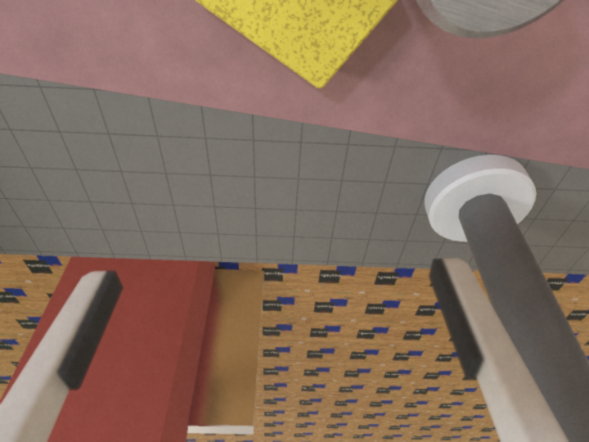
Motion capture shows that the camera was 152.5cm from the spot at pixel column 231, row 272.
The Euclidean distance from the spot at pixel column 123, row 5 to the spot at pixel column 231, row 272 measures 137.1cm.
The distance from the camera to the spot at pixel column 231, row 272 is 152.5cm.
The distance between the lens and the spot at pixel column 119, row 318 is 107.7cm.
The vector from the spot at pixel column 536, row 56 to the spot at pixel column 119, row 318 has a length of 110.6cm.
